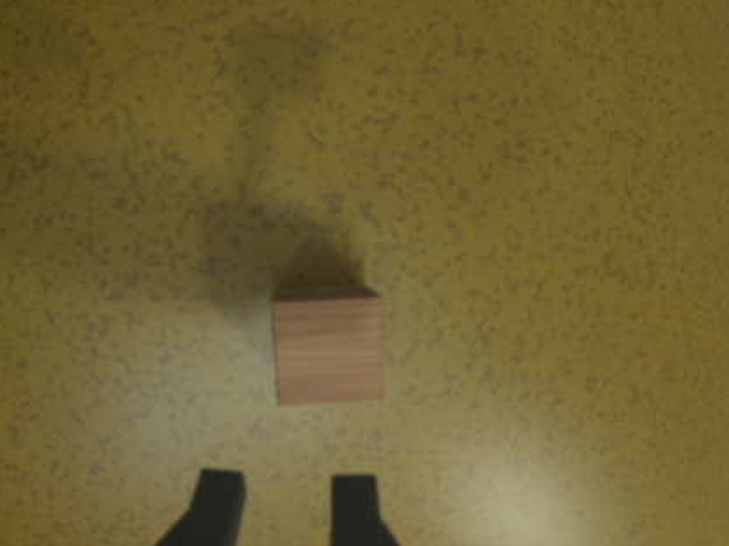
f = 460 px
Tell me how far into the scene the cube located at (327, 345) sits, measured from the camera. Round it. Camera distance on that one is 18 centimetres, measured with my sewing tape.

18 centimetres

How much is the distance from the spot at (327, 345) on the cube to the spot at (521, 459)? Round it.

around 16 centimetres

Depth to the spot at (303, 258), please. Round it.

around 22 centimetres

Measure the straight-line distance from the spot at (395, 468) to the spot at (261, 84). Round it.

around 21 centimetres

